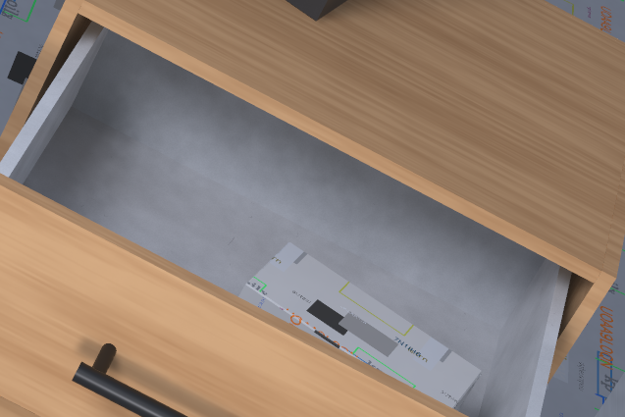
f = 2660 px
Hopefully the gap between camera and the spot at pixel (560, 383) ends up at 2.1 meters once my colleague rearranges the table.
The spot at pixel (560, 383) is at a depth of 4.31 meters.
